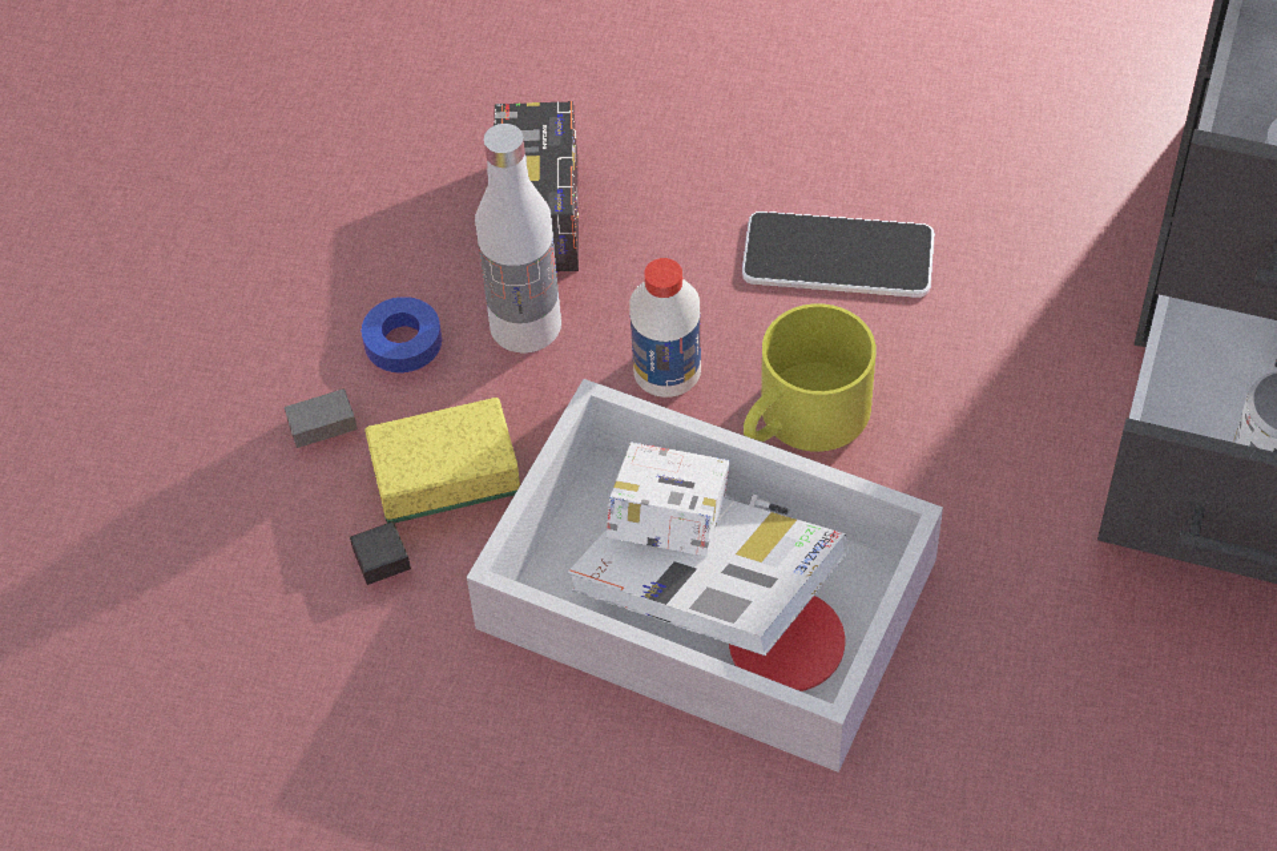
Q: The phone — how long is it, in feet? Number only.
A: 0.5
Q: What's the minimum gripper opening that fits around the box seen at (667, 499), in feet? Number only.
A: 0.3
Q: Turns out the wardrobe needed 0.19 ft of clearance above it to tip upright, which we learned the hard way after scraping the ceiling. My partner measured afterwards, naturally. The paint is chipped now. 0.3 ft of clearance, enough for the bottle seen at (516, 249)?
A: Yes
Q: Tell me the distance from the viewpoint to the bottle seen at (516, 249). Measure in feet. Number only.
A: 6
